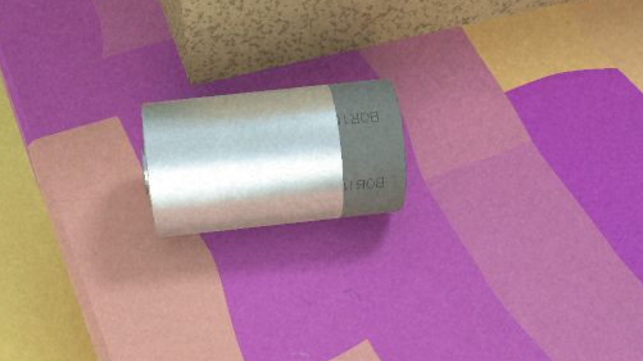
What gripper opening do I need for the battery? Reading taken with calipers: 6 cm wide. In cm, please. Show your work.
Real size ≈ 6.0 cm (as stated)
So the width is 6.0 cm.
